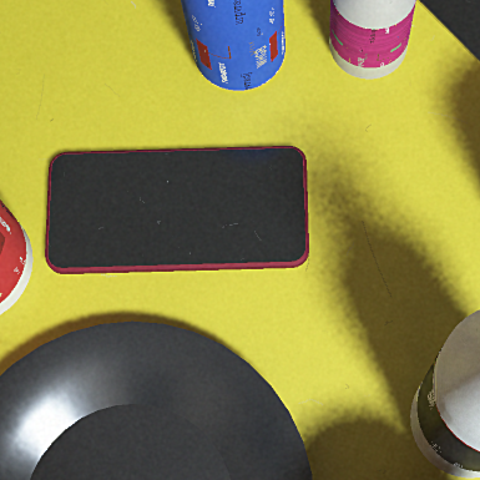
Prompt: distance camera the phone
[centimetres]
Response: 62.2 centimetres

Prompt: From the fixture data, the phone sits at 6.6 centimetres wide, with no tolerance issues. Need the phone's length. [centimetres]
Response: 13.5 centimetres

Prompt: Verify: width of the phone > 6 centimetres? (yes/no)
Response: yes

